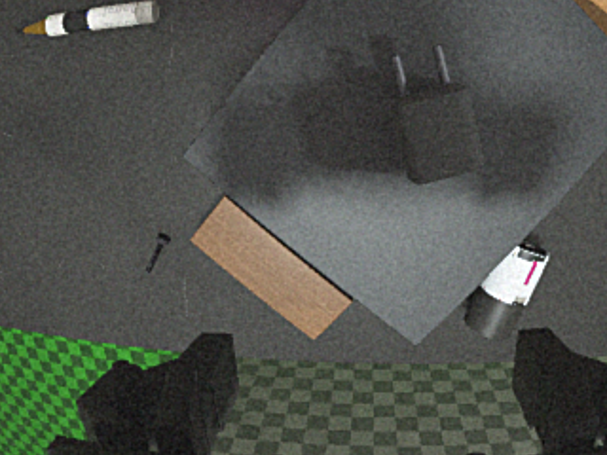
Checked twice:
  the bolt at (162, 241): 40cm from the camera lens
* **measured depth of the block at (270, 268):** 38cm
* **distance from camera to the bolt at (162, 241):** 40cm
